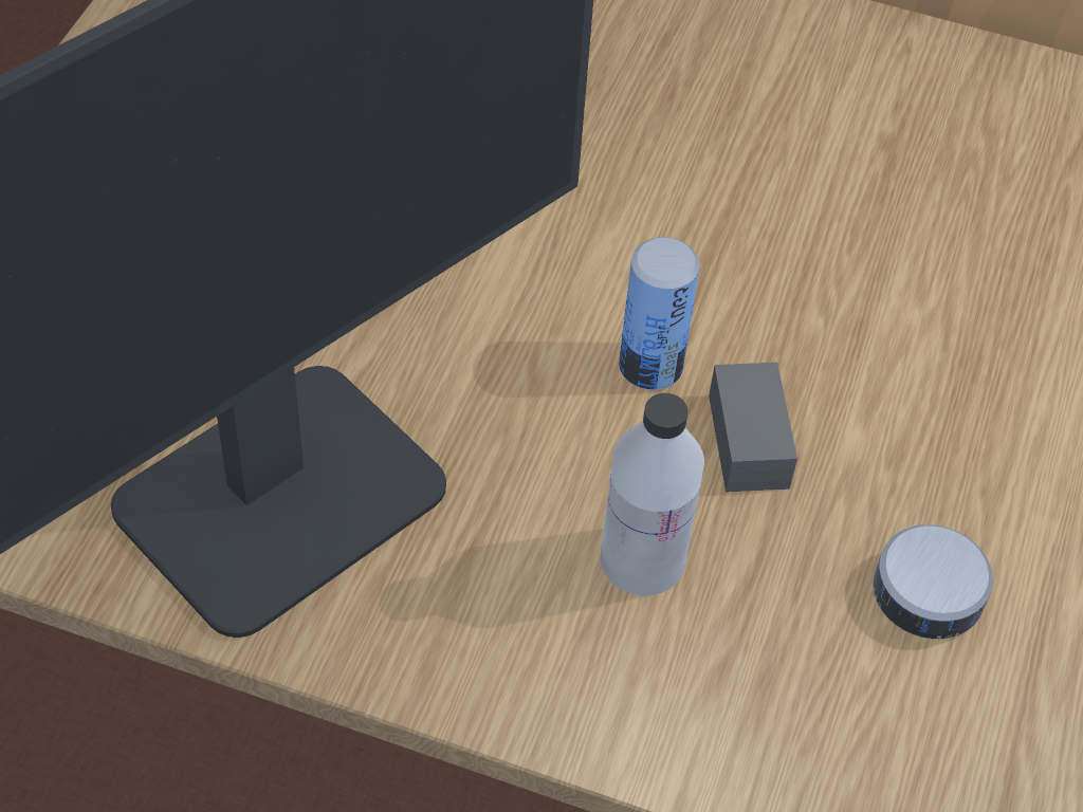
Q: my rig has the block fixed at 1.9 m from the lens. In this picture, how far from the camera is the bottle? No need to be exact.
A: That's 1.7 m.
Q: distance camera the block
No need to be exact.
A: That's given as 1.9 m.
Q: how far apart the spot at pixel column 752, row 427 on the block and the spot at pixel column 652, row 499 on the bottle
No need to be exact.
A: 0.2 m
